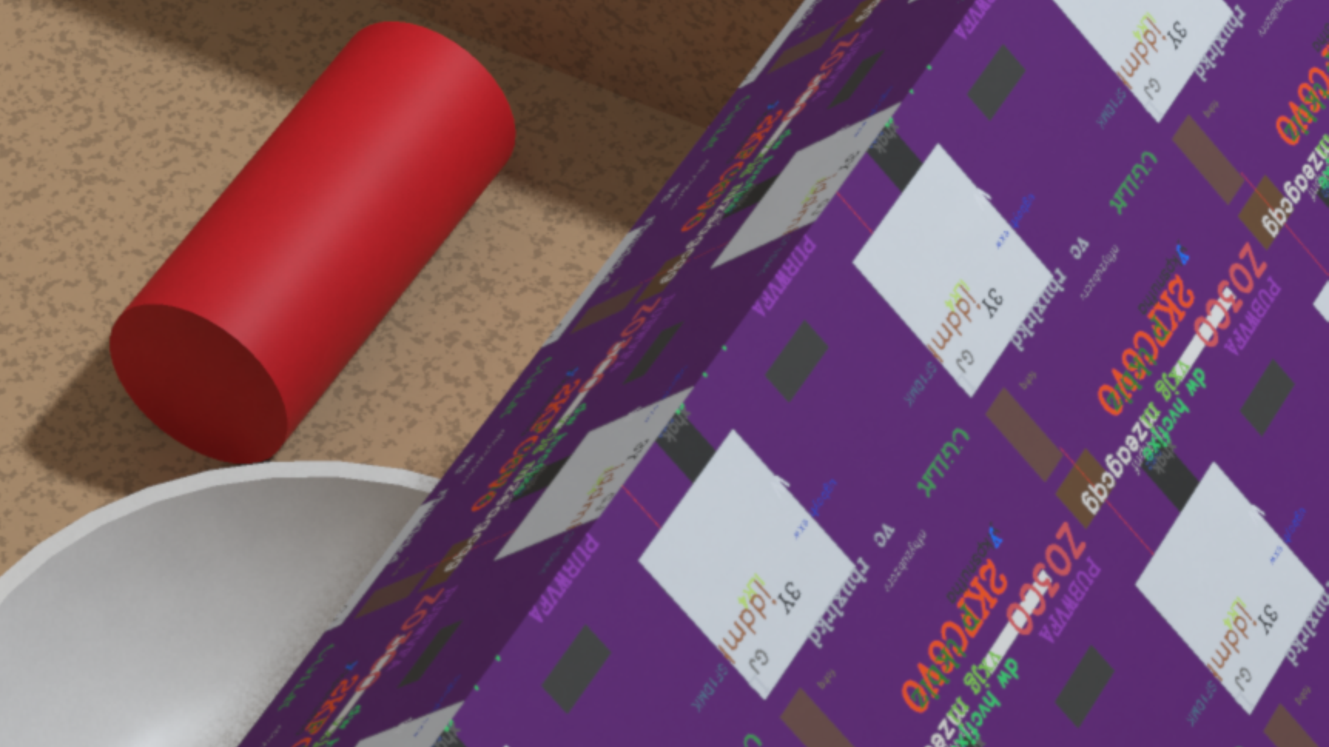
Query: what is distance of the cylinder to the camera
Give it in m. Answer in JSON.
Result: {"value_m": 0.82}
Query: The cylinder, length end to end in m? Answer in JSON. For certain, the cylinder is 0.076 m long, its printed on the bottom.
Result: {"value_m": 0.076}
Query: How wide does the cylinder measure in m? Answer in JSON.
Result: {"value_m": 0.031}
